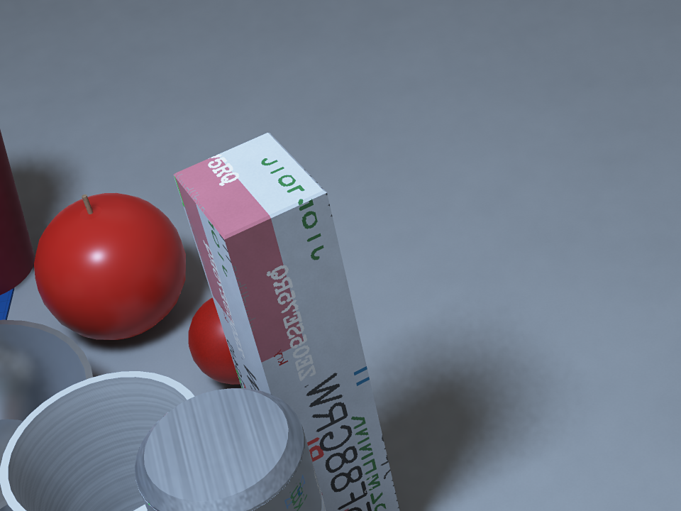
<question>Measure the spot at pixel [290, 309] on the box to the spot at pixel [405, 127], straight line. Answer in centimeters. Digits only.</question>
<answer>33.3</answer>
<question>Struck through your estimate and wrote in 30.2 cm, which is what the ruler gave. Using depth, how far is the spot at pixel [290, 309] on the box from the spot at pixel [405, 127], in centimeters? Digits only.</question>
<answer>30.2</answer>
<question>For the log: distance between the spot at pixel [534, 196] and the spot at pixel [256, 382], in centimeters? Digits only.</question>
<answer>23.8</answer>
